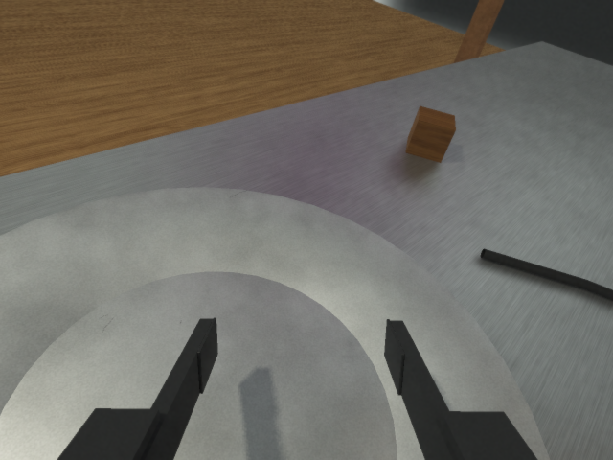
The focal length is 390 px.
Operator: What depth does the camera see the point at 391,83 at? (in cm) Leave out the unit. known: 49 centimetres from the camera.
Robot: 49
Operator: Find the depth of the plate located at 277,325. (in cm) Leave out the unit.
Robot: 19
